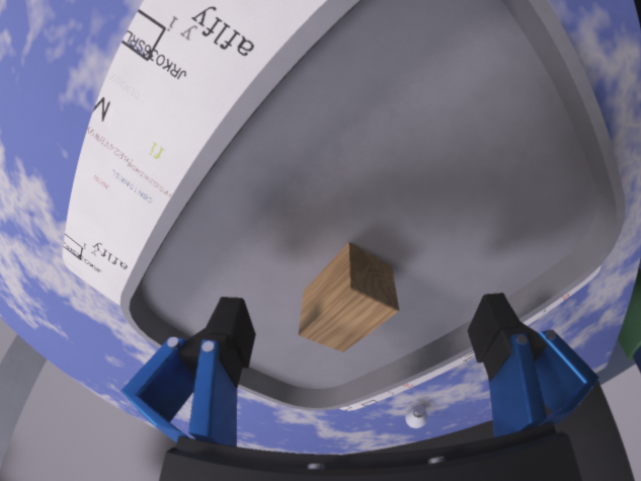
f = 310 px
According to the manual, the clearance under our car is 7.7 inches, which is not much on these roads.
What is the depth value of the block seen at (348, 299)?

roughly 5.3 inches

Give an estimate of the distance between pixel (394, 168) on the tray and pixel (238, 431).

roughly 17.7 inches

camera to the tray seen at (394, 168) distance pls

roughly 5.1 inches

